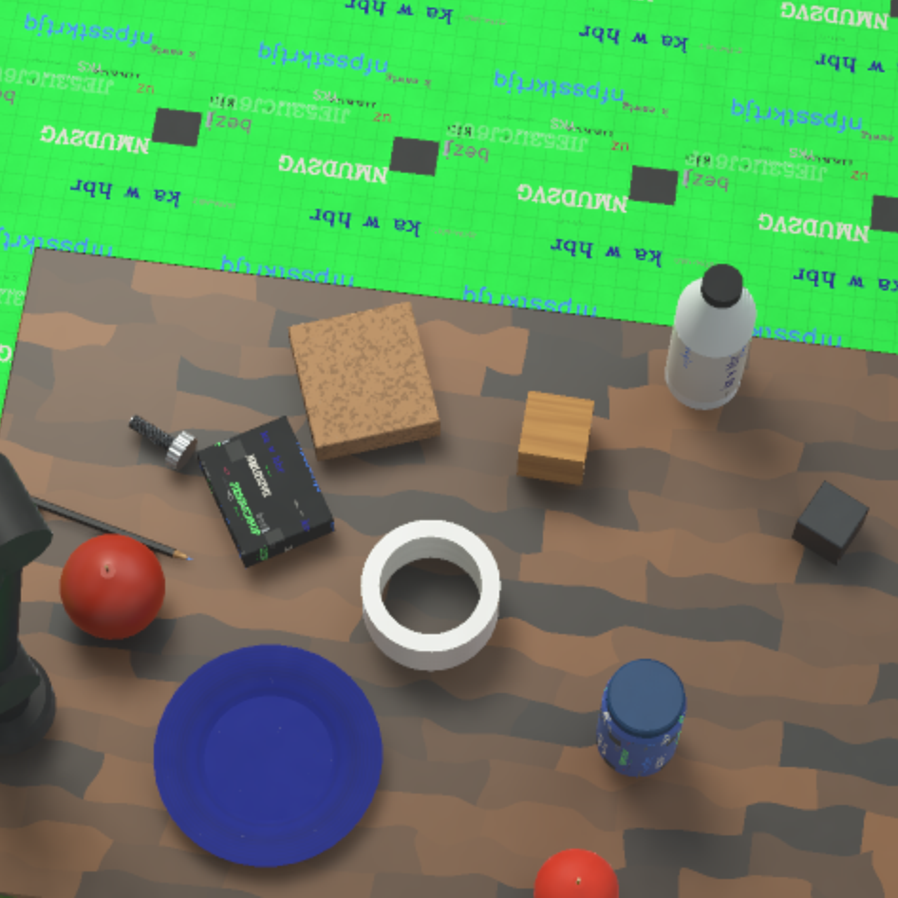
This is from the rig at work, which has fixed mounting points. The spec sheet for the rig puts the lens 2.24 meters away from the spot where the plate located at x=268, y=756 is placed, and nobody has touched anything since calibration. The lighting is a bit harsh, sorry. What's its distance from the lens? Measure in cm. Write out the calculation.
Distance from the camera = 224.0 cm (your figure)
No estimate is needed, so the answer is 224.0 cm.
